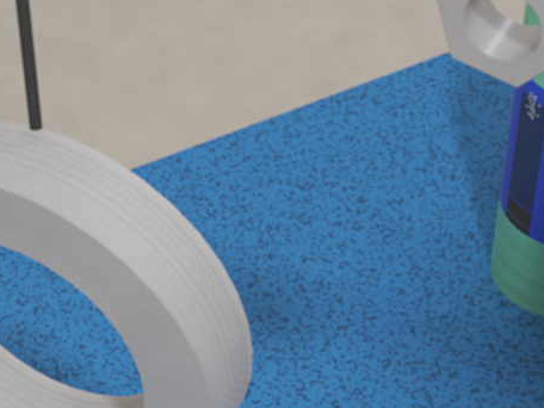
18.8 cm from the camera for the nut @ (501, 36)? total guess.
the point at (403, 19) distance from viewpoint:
236.8 cm
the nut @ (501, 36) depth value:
34 cm
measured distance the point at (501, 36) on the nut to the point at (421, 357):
36.2 cm
